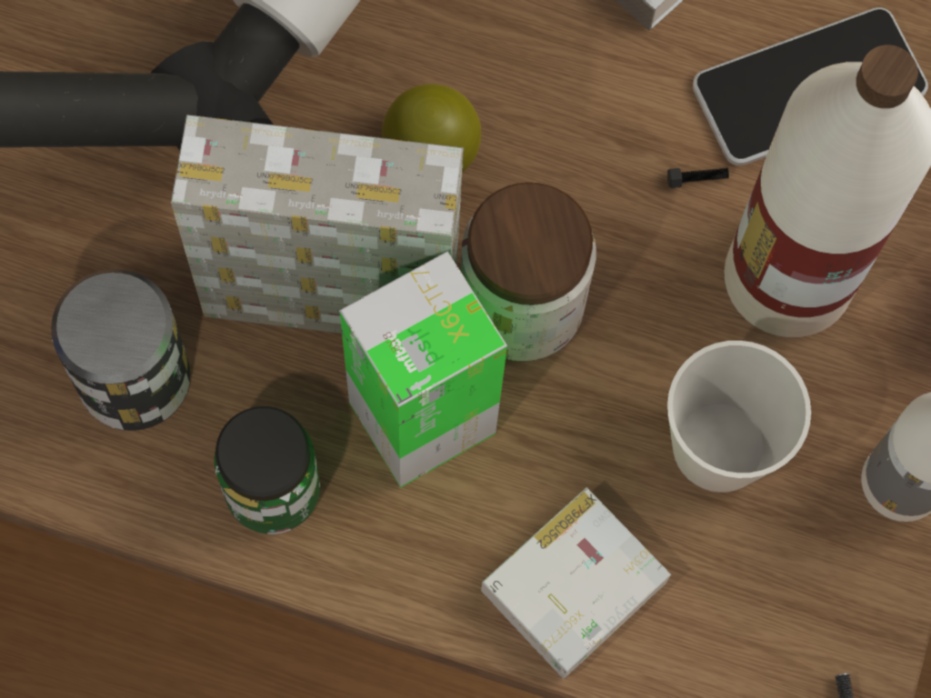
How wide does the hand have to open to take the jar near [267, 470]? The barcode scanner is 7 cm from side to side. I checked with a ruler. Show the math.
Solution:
Depth ≈ 125.1 cm
Opposite edges: (220, 485), (314, 454)
Span in the image = √((314 - 220)² + (485 - 454)²) = 99 px
Focal length ≈ 2060 px
Actual span = depth · span in the image / focal length = 125.1 · 99 / 2060 = 6.0 cm
